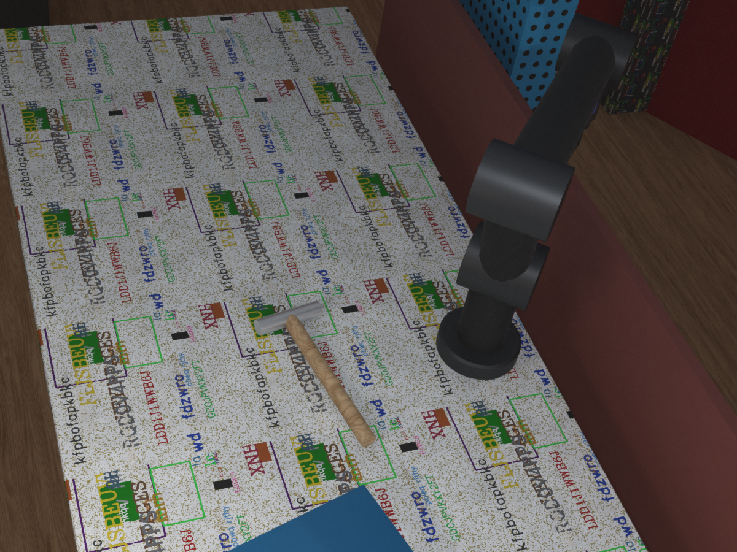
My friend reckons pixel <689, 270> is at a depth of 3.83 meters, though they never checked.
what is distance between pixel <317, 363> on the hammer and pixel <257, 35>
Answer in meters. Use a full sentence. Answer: The distance from pixel <317, 363> on the hammer to pixel <257, 35> is 0.91 meters.
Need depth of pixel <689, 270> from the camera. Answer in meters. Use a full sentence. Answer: Seen from the camera, pixel <689, 270> lies at a depth of 3.23 meters.
